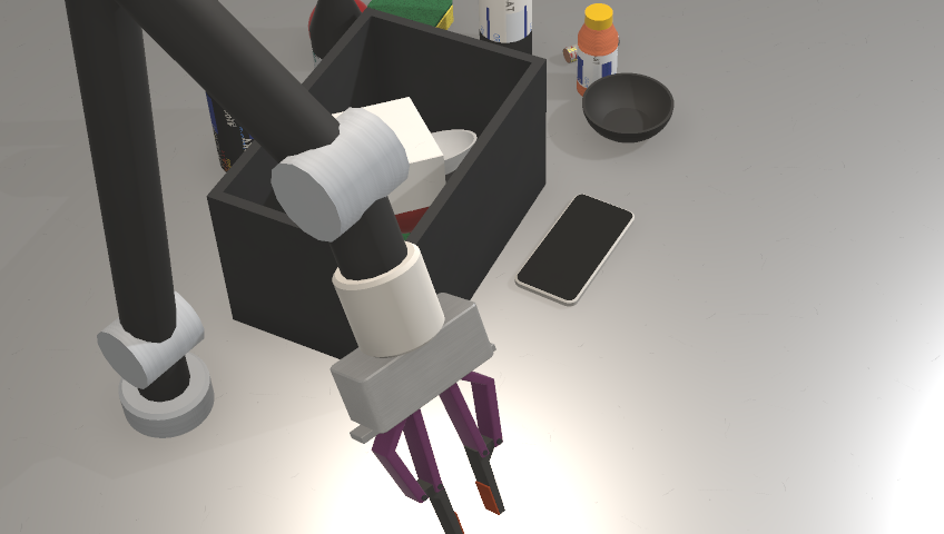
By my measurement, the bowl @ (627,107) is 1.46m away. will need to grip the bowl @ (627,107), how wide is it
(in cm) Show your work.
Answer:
Distance ≈ 146.0 cm (given)
Endpoints: (582, 107), (672, 107)
Span in pixels = 672 − 582 = 90 px
Focal length ≈ 1580 px
Physical span = distance × span in pixels ÷ focal length = 146.0 × 90 ÷ 1580 = 8.3 cm
